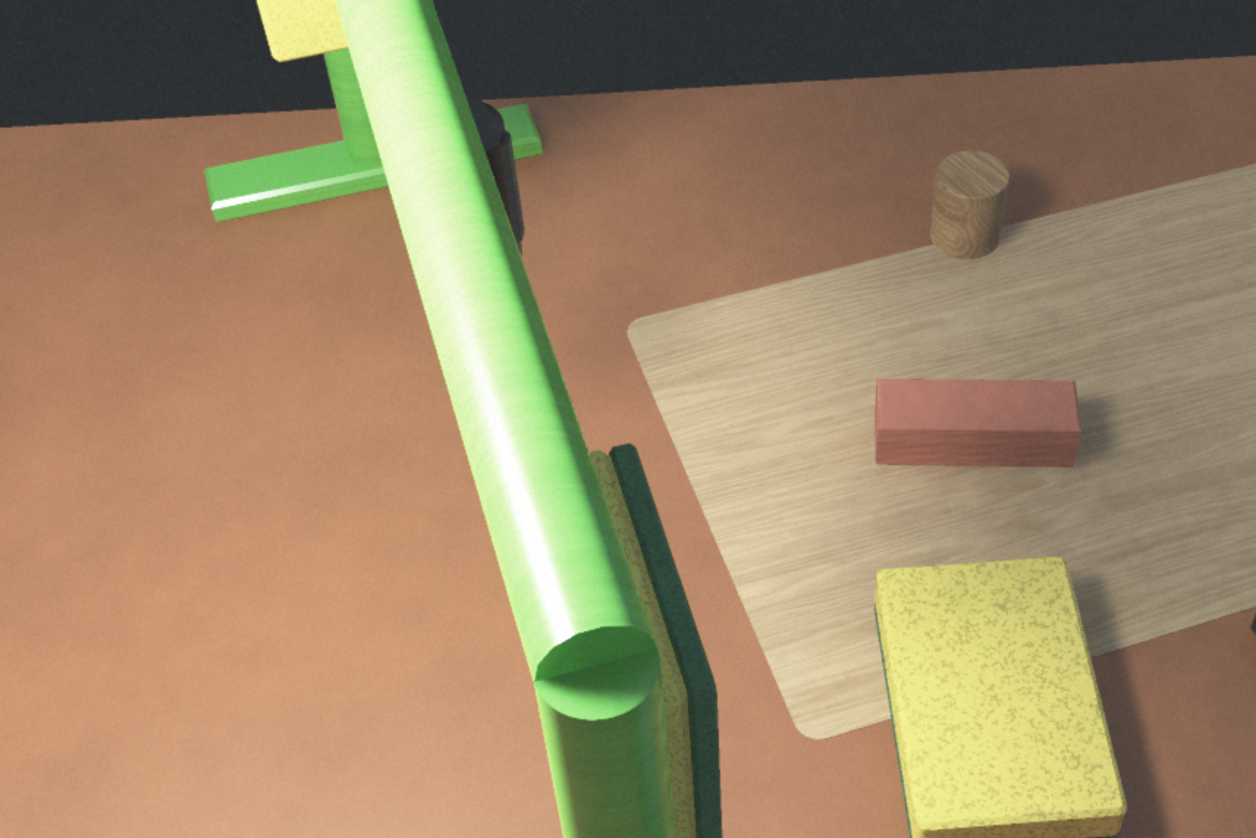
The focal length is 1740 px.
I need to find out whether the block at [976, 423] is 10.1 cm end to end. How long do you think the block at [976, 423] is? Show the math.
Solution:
Depth ~ 72.0 cm
Endpoints: (875, 421), (1080, 424)
Size in pixels = sqrt((1080 - 875)**2 + (424 - 421)**2) = 205 px
Real size = depth * size in pixels / focal length = 72.0 * 205 / 1740 = 8.5 cm
